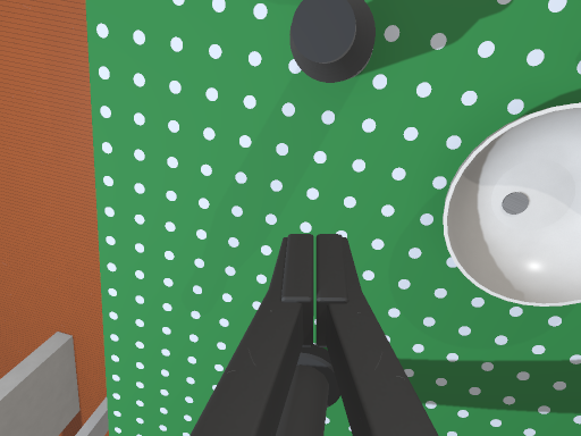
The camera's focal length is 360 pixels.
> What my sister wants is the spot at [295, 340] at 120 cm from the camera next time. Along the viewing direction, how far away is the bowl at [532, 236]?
33 cm
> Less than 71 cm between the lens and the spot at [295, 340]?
yes
